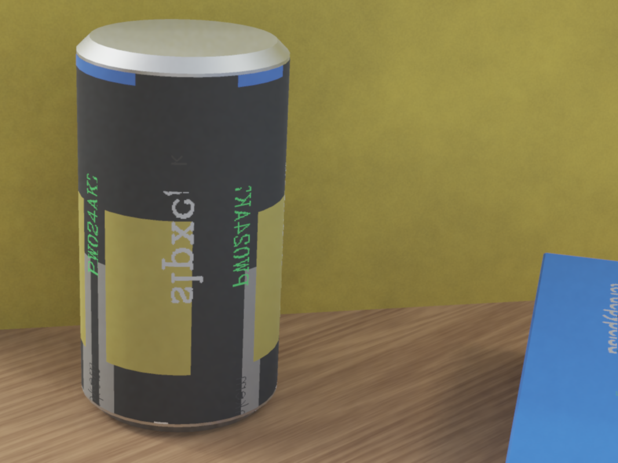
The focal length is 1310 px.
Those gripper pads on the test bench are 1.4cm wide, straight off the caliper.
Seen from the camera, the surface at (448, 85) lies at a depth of 50cm.
